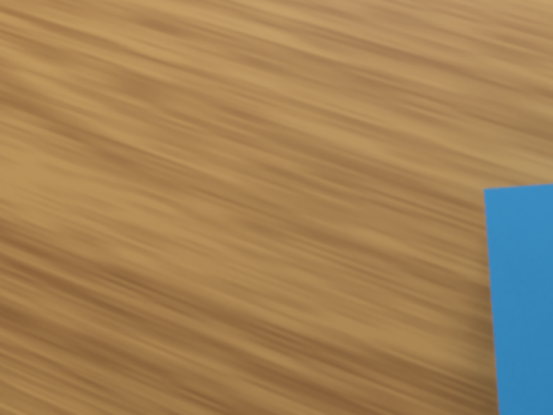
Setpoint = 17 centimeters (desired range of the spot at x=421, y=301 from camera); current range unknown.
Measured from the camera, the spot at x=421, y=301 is 20 centimeters away.
